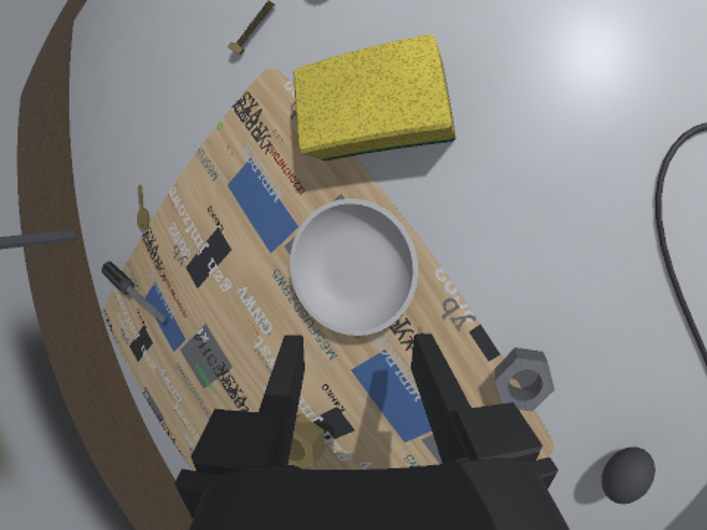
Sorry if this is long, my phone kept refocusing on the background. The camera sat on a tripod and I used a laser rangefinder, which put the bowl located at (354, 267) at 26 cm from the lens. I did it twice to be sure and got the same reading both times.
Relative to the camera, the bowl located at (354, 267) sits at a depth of 26 cm.
